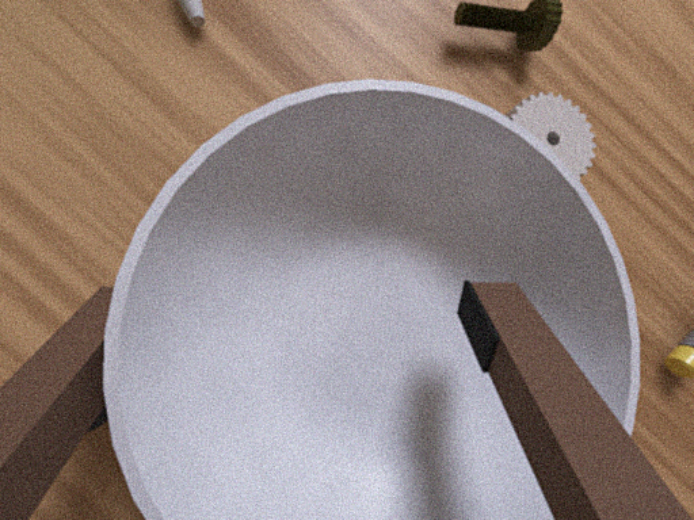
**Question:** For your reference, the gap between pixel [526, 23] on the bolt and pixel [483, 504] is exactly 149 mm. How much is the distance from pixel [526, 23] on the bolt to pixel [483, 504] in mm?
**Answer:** The answer is 149 mm.

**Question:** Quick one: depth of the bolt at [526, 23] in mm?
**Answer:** The depth is 114 mm.

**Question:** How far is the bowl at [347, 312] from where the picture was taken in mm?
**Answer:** 100 mm from the camera.

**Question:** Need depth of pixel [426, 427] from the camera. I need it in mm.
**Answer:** The camera is 99 mm from pixel [426, 427].

